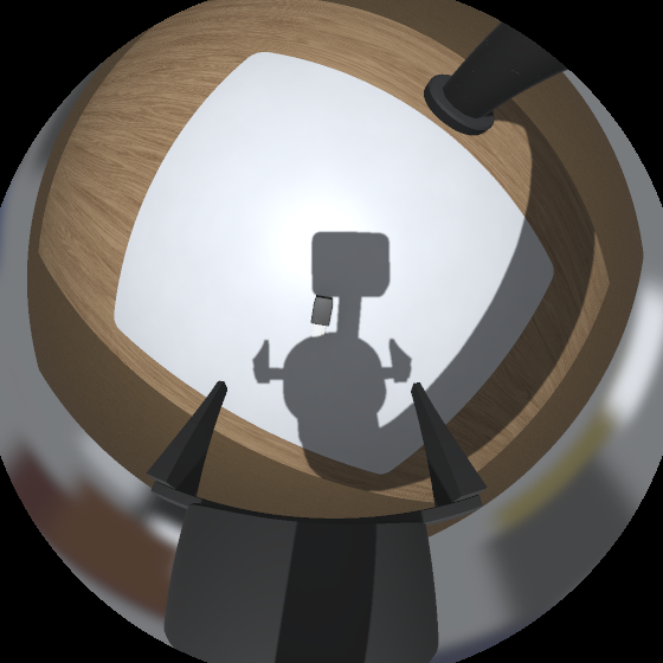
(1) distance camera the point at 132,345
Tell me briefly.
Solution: Estimated at 236 mm.
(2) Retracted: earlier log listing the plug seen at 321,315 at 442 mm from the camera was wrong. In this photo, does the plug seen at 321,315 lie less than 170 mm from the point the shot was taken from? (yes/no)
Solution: No.
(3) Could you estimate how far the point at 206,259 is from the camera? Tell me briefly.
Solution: 201 mm or so.
